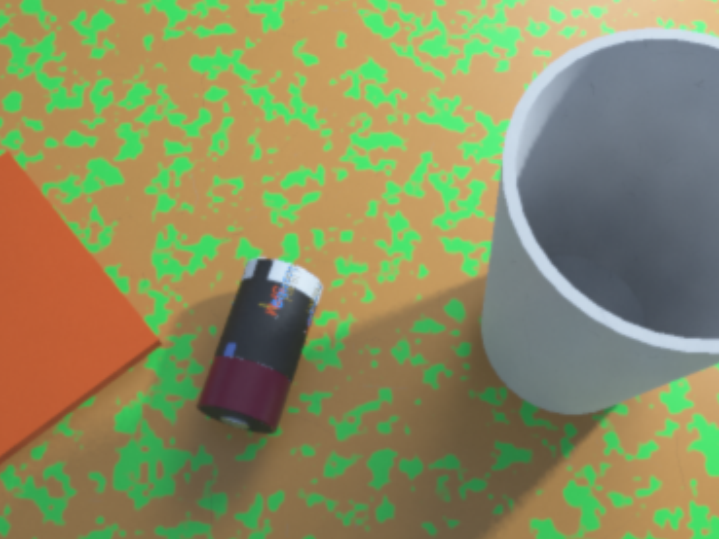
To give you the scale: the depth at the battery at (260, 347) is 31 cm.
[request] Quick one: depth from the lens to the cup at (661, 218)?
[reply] 31.3 cm
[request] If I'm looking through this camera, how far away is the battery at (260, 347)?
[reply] 31 cm
